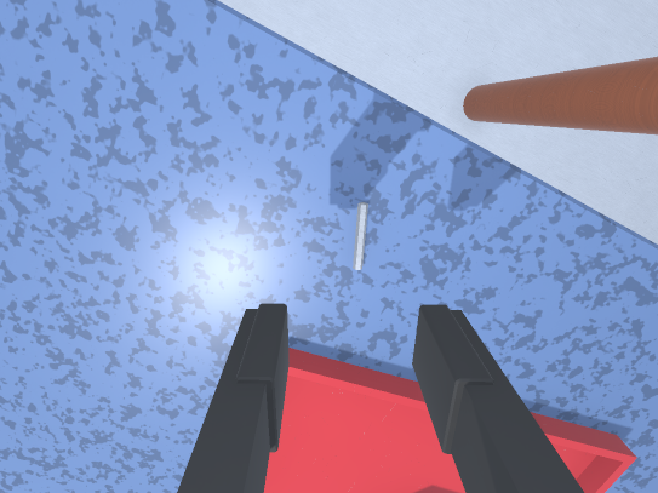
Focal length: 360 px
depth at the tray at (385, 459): 9.1 inches
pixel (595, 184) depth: 41.8 inches
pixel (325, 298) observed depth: 7.6 inches
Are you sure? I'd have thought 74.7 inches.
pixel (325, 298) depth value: 7.6 inches
